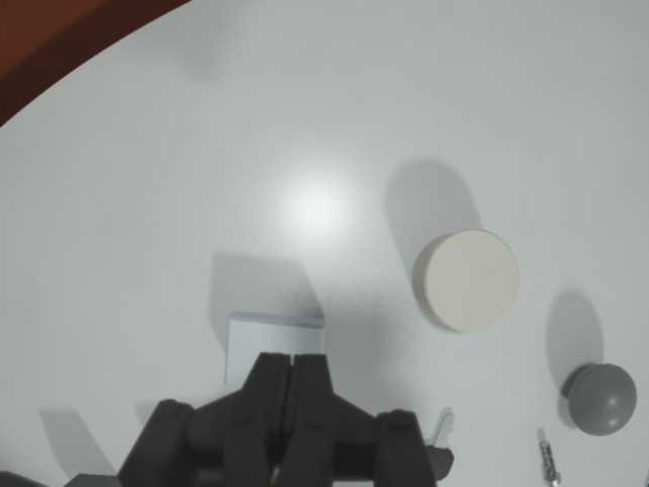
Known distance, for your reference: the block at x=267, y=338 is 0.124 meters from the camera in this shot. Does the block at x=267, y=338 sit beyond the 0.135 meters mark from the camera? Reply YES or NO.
NO

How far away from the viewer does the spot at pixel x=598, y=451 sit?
approx. 0.135 meters

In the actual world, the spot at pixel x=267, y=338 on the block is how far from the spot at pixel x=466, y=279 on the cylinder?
approx. 0.067 meters

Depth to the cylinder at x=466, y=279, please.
approx. 0.12 meters

